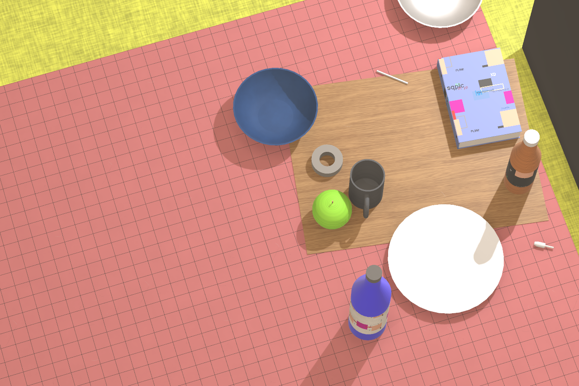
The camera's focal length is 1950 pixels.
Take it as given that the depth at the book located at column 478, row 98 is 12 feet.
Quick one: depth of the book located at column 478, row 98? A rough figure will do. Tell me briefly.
12 feet, as you mentioned.
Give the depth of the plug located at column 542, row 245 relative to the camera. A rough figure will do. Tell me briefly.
The camera is 12 feet from the plug located at column 542, row 245.
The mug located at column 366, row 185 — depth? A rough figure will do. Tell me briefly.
12 feet from the camera.
